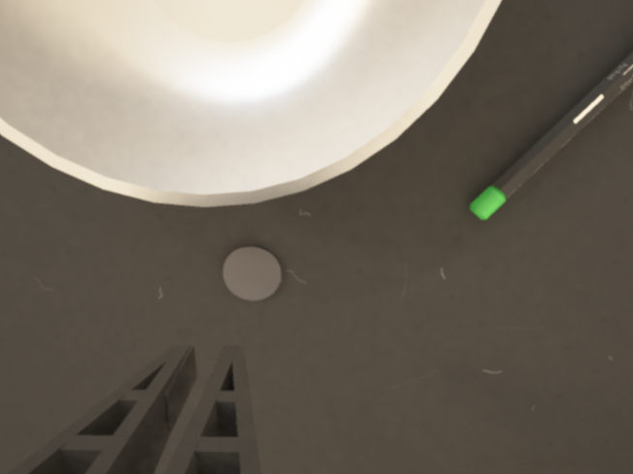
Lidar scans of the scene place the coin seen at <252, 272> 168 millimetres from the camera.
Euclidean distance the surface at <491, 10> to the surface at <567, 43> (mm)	70
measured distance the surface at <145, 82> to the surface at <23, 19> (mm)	35
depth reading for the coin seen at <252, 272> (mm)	168
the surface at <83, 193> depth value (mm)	161
